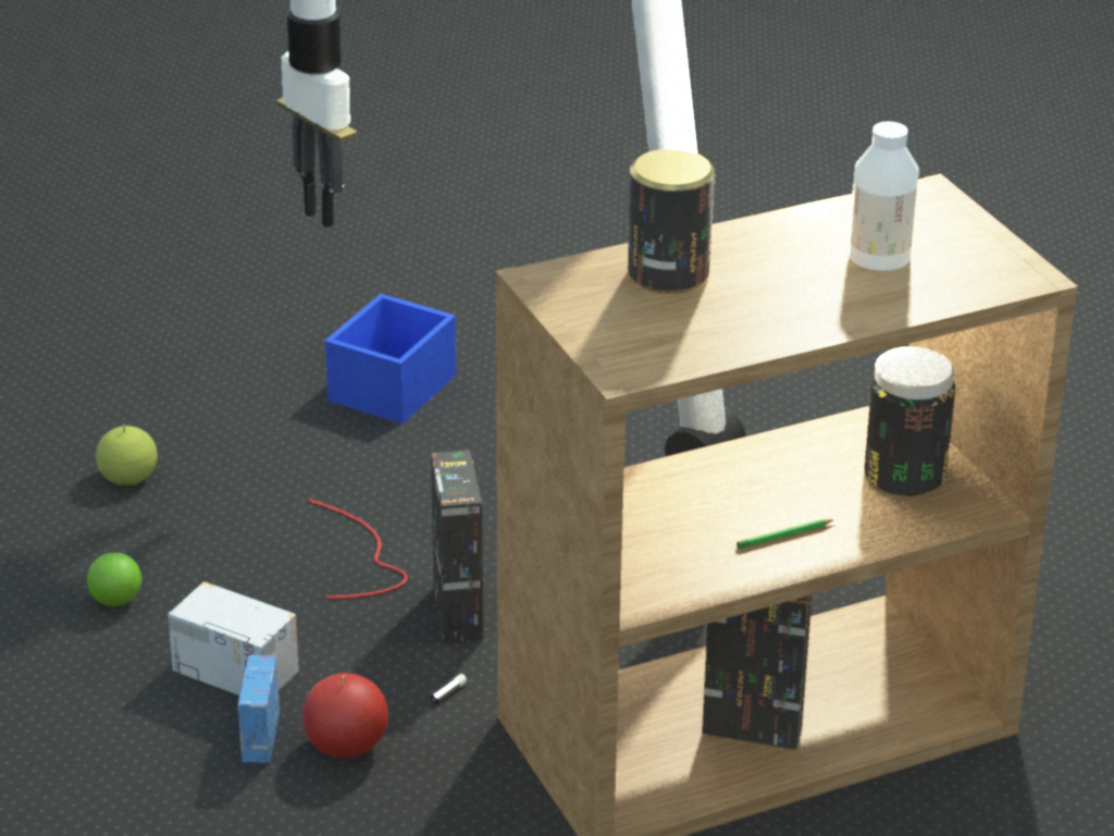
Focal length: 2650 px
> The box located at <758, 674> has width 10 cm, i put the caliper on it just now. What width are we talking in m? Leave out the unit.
0.1
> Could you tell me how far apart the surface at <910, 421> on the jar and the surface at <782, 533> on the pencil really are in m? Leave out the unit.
0.16
